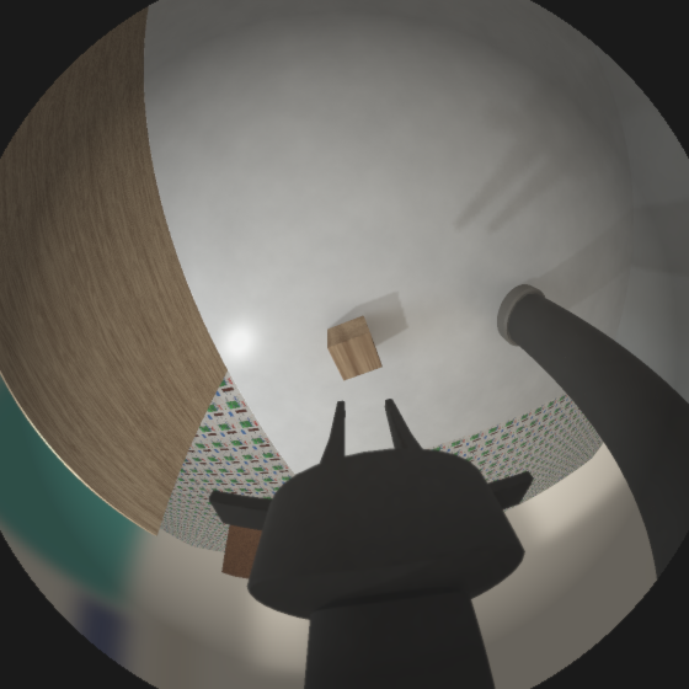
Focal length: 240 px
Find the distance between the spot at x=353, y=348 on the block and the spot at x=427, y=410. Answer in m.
0.197 m
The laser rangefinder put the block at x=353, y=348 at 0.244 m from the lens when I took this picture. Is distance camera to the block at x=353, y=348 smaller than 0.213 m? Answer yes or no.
No
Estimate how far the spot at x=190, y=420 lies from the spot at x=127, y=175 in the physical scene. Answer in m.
0.754 m
